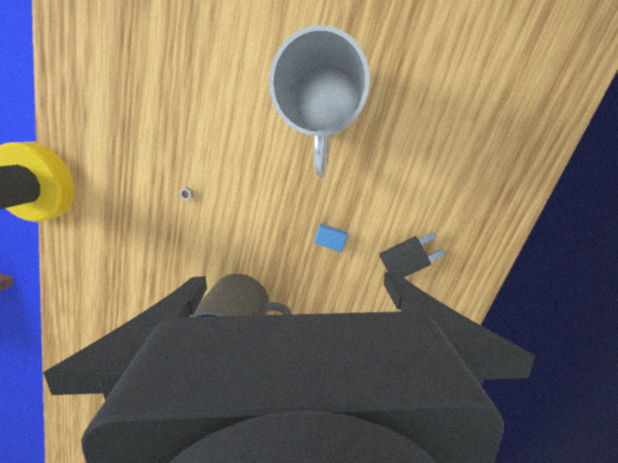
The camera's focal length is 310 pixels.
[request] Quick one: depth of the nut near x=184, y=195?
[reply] 13.7 inches
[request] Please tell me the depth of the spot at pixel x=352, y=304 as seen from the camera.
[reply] 14.6 inches
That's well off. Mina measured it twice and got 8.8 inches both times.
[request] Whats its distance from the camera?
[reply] 8.8 inches
